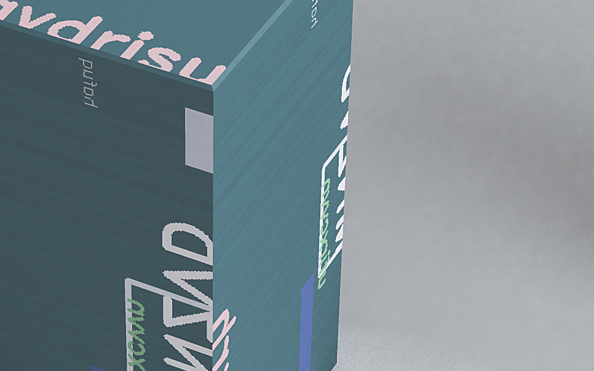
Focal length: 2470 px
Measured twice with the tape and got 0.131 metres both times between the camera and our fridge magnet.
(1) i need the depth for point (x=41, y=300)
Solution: 0.523 metres
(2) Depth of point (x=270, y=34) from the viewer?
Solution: 0.485 metres
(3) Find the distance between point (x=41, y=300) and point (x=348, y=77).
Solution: 0.082 metres
